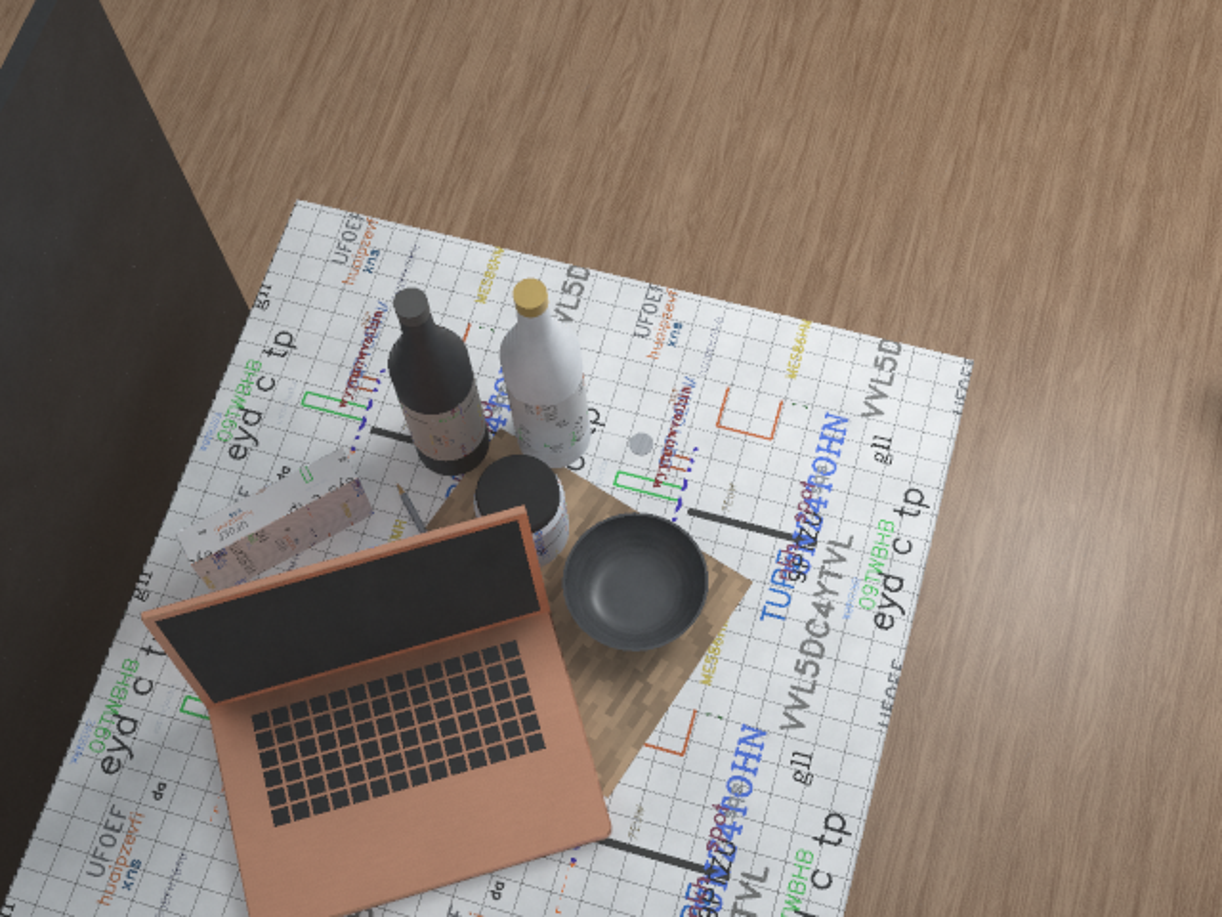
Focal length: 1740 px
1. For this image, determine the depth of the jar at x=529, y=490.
Close to 1.7 m.
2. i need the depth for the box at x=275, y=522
Its depth is about 1.7 m.
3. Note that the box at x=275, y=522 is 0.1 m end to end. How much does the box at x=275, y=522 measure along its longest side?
That's given as 0.1 m.
